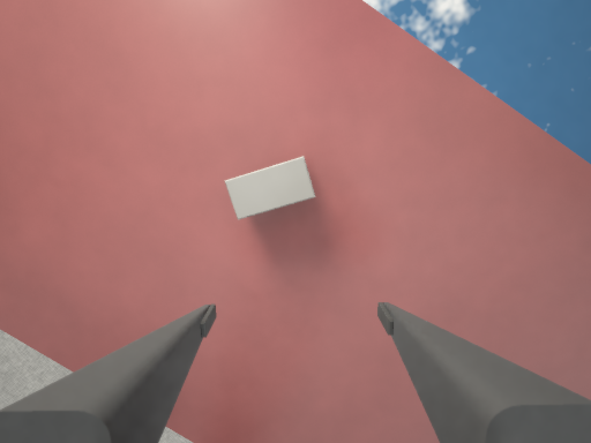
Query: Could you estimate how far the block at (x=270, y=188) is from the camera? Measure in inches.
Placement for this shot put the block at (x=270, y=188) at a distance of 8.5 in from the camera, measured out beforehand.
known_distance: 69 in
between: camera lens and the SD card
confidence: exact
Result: That's given as 8.5 in.
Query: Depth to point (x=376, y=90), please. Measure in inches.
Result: 9.2 in.
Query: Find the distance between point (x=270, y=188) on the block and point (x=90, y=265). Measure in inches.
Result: Straight line: 8.6 in.
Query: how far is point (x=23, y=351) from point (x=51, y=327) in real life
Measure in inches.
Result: Straight line: 76 in.
